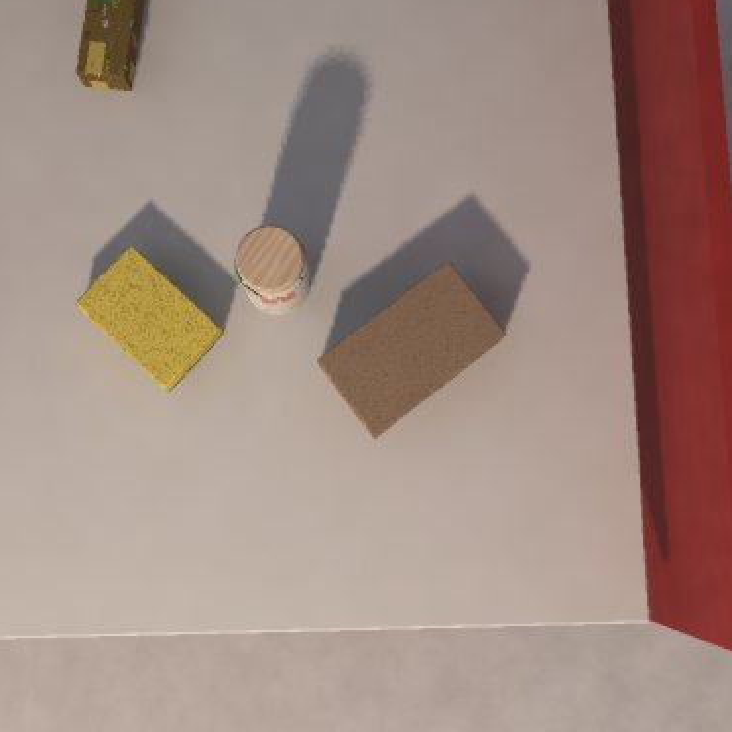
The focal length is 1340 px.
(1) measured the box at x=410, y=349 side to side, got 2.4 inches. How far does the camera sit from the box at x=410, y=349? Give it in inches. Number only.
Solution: 33.4
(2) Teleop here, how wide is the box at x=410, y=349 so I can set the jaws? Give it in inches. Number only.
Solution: 2.4
